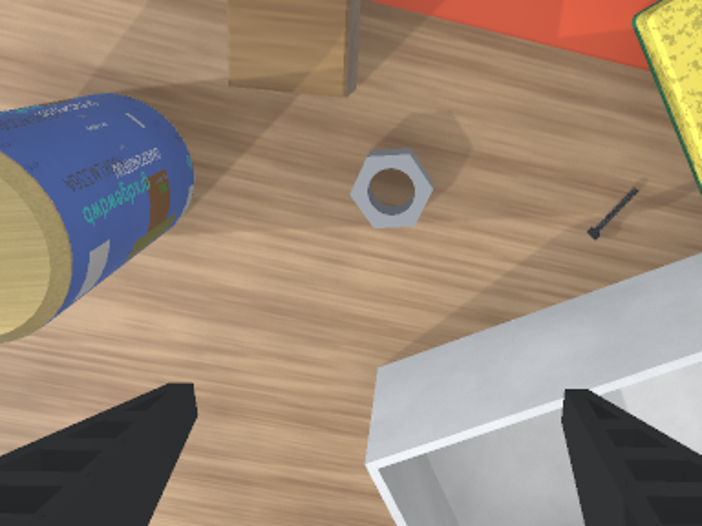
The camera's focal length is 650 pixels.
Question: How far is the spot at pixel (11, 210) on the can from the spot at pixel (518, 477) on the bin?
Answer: 0.276 m

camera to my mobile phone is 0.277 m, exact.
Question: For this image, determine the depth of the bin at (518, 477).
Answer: 0.35 m

